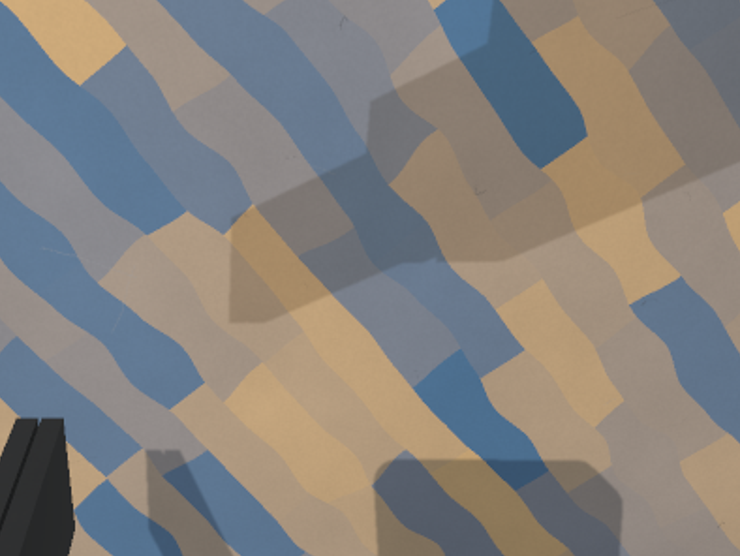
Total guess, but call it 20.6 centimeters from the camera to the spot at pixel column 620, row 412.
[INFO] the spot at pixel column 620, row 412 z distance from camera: 21 centimeters
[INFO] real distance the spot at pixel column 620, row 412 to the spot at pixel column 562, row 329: 2.8 centimeters
